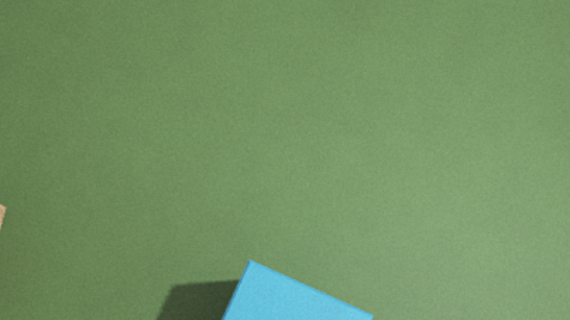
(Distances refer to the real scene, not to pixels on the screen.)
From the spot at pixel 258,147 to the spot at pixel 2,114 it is 0.13 metres.
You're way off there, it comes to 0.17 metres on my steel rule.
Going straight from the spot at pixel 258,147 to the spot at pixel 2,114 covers 0.17 metres.
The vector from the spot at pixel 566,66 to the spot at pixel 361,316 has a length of 0.26 metres.
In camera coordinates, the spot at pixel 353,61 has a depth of 0.38 metres.
